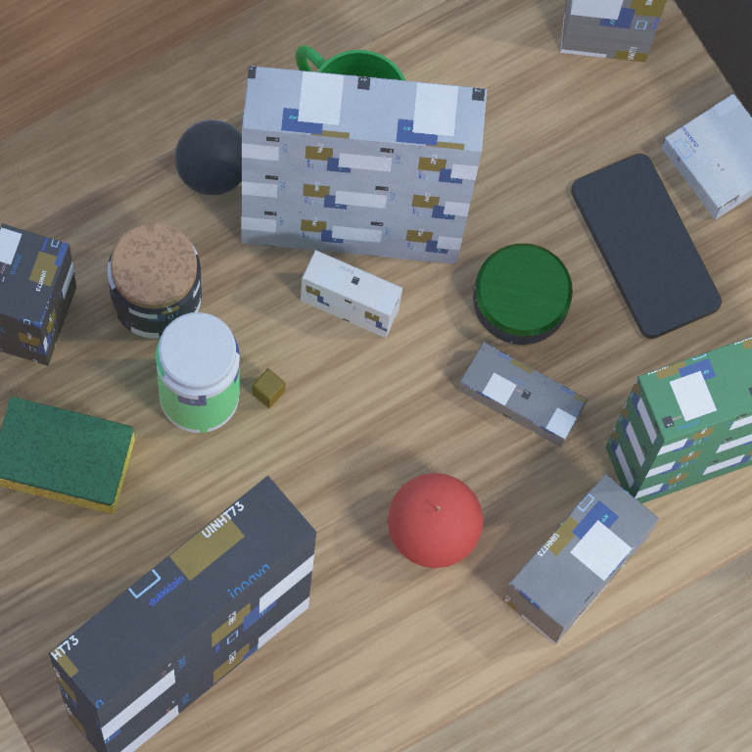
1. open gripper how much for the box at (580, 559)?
Roughly 0.06 m
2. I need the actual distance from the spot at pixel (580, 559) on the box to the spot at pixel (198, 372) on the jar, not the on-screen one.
Roughly 0.36 m
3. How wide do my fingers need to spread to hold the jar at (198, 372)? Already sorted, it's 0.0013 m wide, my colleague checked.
0.0013 m can't be right. It looks like about 0.07 m.
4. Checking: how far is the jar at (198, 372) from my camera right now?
Roughly 2.57 m
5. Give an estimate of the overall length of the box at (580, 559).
Roughly 0.14 m
